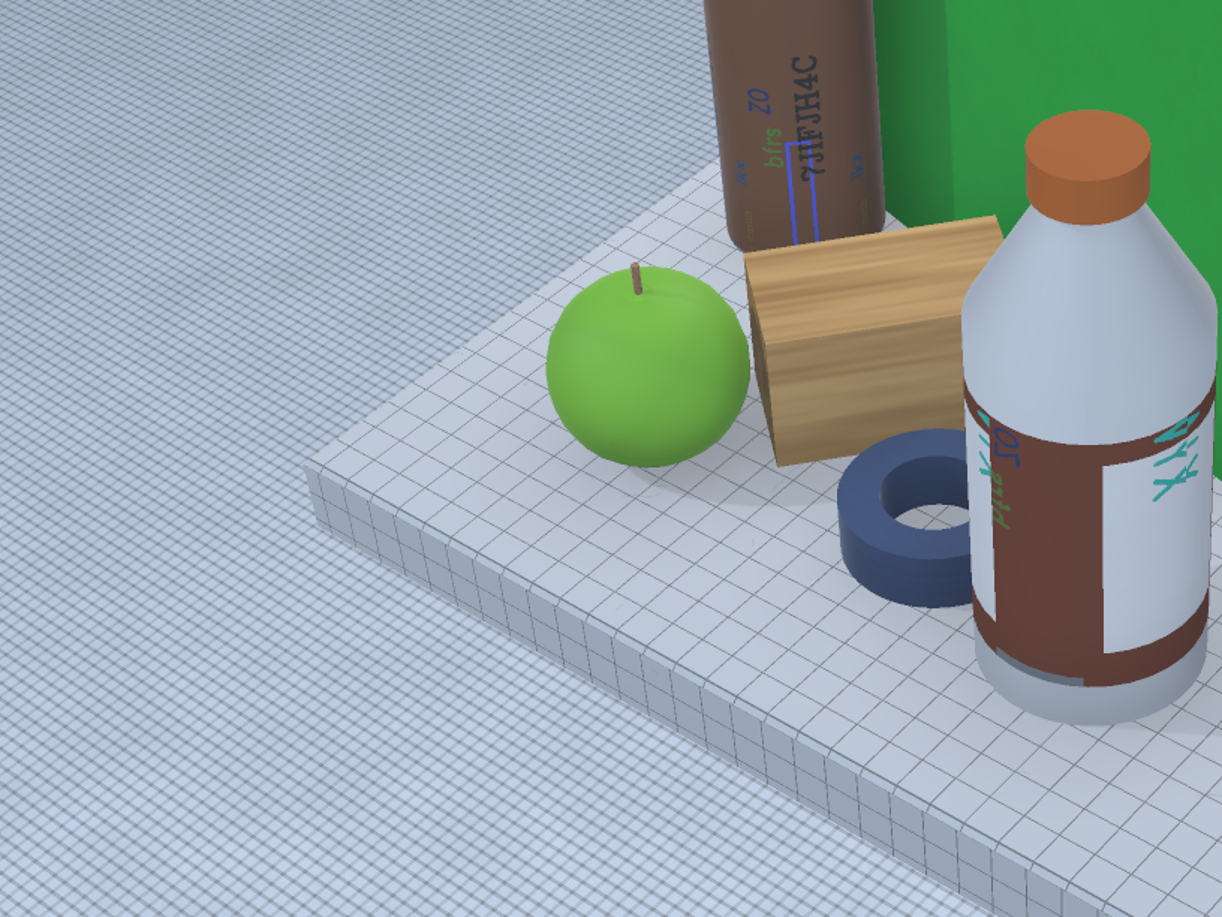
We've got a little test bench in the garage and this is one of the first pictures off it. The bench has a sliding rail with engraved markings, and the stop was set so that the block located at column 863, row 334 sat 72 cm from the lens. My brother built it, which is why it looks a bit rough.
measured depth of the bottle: 60.8 cm
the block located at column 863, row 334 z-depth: 72 cm
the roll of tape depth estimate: 69.4 cm
